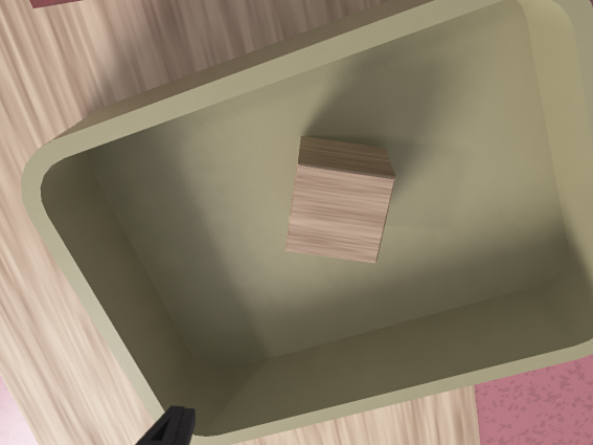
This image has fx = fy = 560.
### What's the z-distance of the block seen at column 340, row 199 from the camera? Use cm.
about 22 centimetres

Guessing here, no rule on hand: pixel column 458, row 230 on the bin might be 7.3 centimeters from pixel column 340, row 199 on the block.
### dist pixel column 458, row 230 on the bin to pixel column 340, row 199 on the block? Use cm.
about 7.7 centimetres

